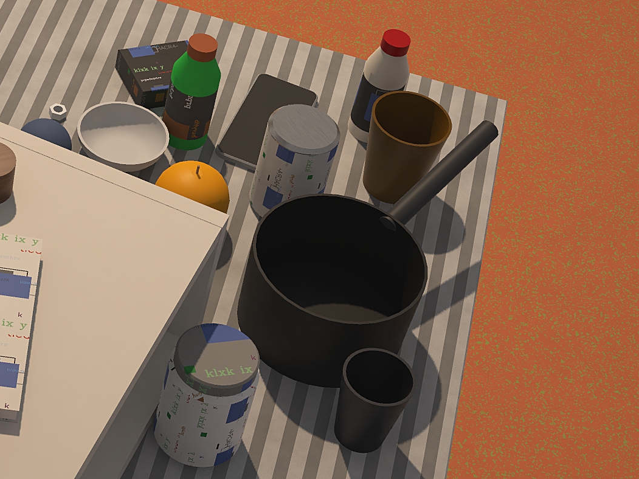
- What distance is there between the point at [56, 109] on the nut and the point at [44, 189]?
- approximately 0.34 m
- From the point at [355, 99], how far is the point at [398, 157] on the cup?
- approximately 0.13 m
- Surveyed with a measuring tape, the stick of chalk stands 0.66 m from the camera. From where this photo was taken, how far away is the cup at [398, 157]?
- approximately 1.85 m
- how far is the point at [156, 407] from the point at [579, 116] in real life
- approximately 2.07 m
